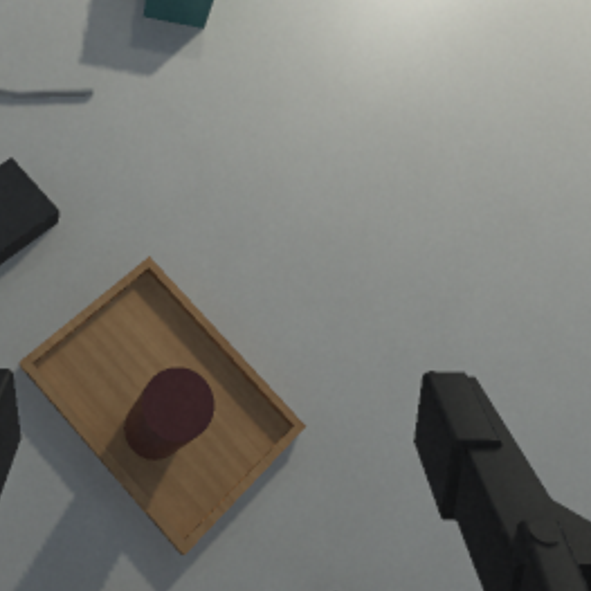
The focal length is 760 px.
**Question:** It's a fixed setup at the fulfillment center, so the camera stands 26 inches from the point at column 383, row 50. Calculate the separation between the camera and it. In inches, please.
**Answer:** 26 inches

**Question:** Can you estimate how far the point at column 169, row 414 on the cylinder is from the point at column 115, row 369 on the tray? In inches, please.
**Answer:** 4 inches

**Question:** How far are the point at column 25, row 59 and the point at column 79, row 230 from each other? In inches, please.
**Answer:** 5.8 inches

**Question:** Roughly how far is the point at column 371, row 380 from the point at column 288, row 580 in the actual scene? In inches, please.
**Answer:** 5.7 inches

